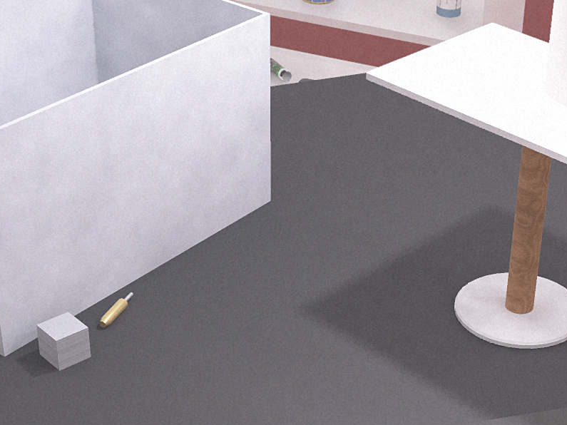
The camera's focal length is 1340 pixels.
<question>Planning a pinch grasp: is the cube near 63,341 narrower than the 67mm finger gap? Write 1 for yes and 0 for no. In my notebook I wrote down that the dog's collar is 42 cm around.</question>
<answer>1.</answer>
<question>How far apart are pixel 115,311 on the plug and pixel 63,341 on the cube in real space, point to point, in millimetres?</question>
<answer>88mm.</answer>
